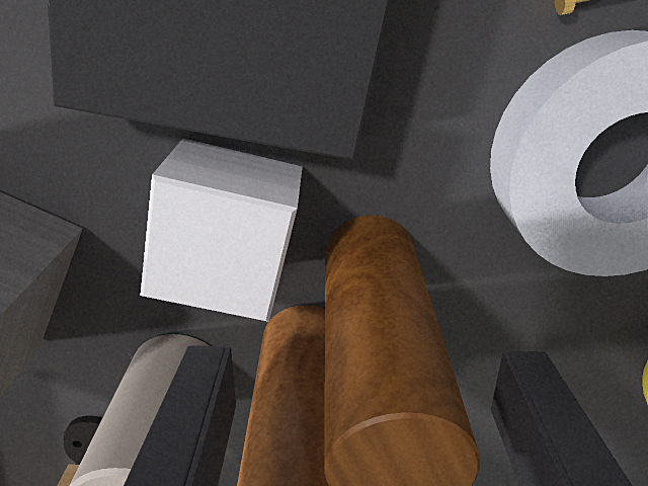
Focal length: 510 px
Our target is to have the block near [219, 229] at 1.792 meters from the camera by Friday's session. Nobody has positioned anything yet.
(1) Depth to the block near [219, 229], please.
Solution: 0.132 meters
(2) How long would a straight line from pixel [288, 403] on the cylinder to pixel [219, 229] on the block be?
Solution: 0.052 meters
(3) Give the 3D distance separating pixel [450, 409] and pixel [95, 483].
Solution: 0.101 meters
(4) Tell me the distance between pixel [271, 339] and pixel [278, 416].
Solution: 0.037 meters
